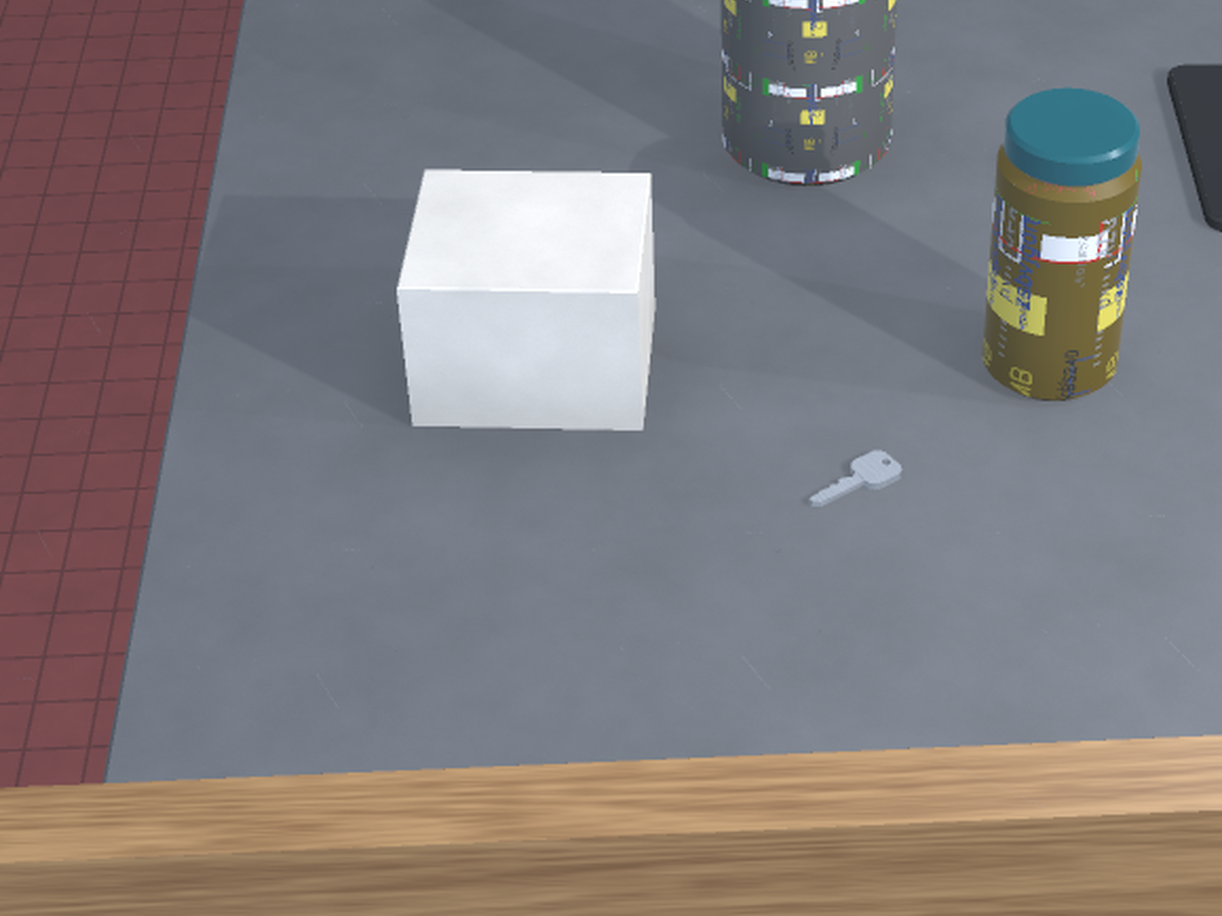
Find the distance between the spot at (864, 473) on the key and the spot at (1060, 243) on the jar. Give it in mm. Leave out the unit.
130
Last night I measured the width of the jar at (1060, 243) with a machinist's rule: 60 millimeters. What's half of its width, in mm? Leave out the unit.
30
